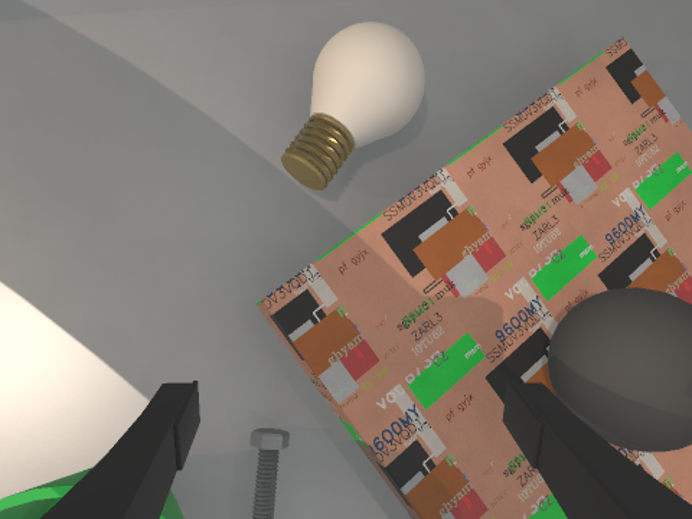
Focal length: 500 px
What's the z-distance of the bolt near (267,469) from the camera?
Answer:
0.224 meters
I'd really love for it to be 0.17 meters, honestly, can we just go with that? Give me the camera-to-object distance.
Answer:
0.224 meters
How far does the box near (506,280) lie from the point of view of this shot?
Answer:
0.246 meters
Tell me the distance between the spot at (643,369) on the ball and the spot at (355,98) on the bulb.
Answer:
0.156 meters
